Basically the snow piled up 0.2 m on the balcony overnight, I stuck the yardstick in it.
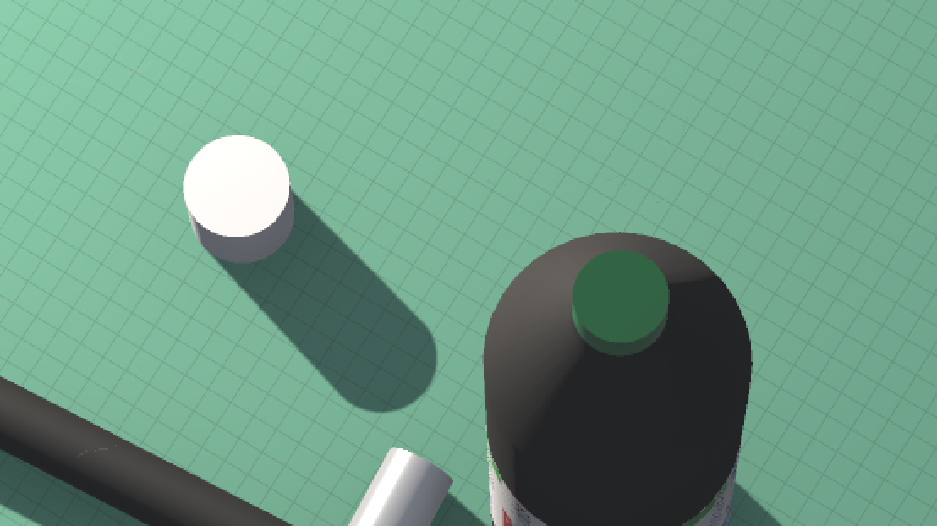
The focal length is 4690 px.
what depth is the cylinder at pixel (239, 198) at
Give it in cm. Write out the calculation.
True size ~ 3.9 cm
Edge pixels: (188, 212), (290, 186)
Apparent size = sqrt((290 - 188)**2 + (212 - 186)**2) = 105 px
Depth = focal length * true size / apparent size = 4690 * 3.9 / 105 = 174.2 cm
